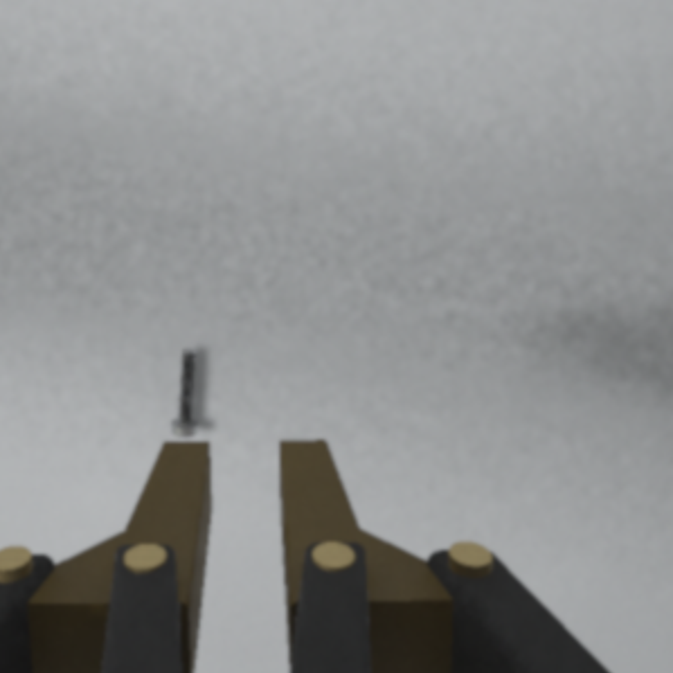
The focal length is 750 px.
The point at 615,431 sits 237 millimeters from the camera.
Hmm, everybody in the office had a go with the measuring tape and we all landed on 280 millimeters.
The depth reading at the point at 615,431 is 280 millimeters.
